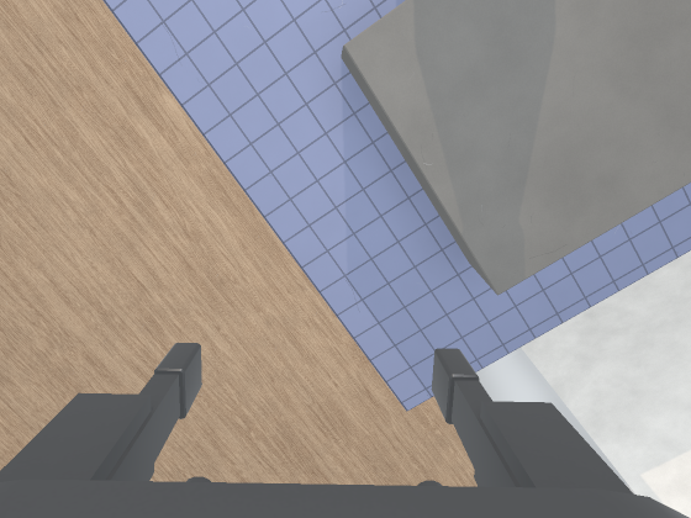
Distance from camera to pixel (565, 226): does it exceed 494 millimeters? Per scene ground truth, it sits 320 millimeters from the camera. Nope.
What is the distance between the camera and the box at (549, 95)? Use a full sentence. The depth of the box at (549, 95) is 294 millimeters.
